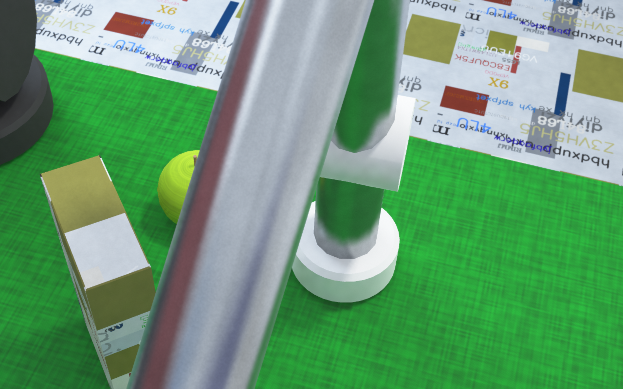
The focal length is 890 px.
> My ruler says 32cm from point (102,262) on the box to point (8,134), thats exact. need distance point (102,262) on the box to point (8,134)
32cm.
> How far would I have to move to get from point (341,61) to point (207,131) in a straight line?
6.4cm.
